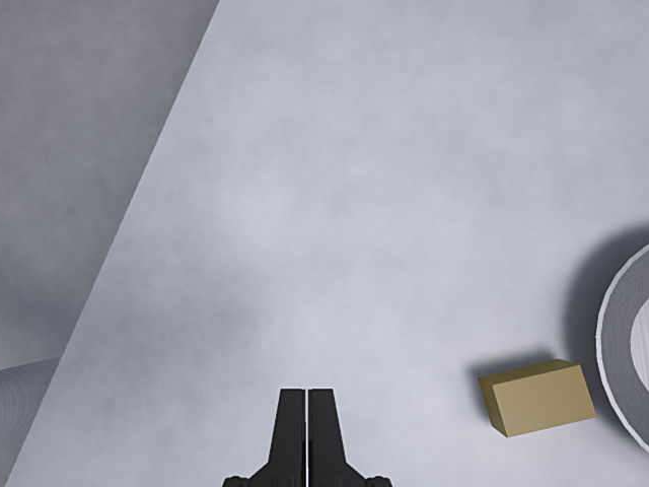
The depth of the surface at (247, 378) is 12 inches.
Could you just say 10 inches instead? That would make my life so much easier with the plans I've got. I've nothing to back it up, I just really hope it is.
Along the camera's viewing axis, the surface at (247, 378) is 12 inches out.
